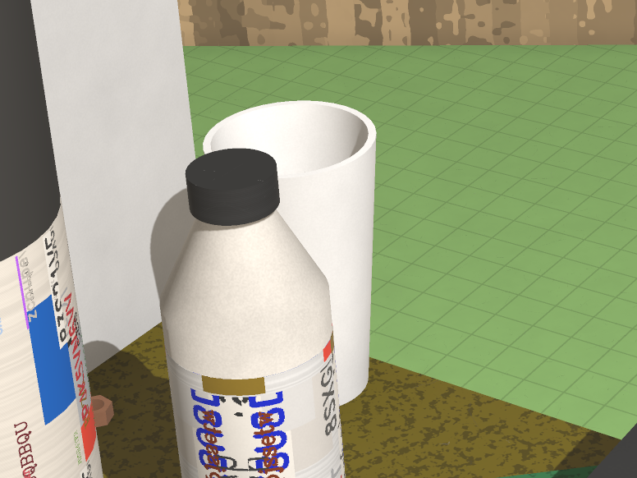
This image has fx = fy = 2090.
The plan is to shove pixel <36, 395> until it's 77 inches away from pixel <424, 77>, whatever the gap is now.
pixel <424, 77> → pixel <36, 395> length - 99 inches
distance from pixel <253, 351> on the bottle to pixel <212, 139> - 6 inches
